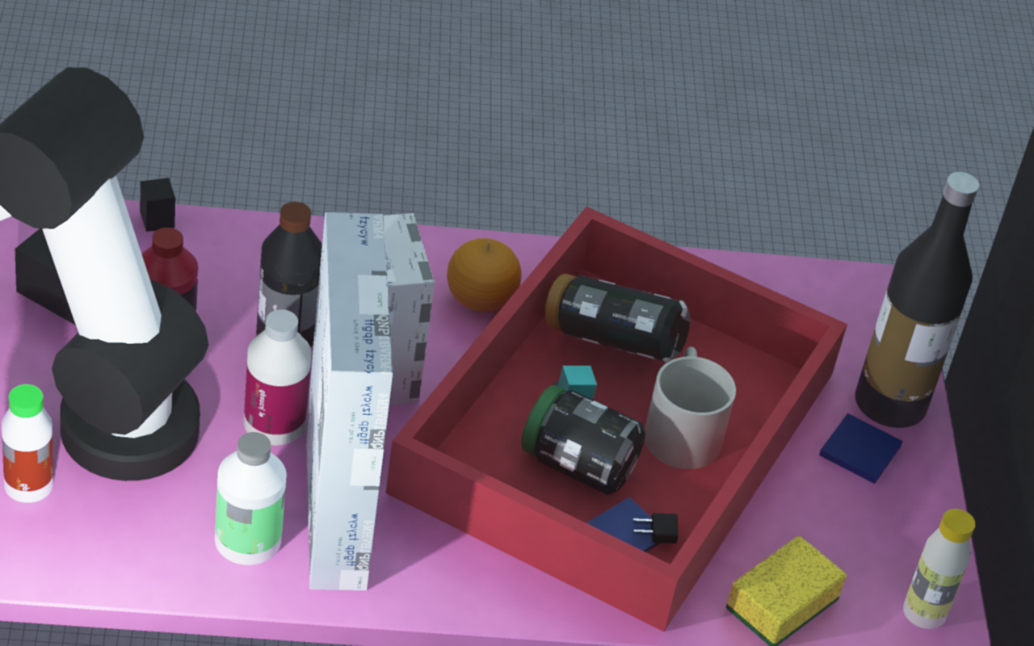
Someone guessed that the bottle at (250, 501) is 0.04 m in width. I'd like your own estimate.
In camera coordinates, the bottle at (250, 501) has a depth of 2.21 m.
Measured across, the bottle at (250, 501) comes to 0.06 m.
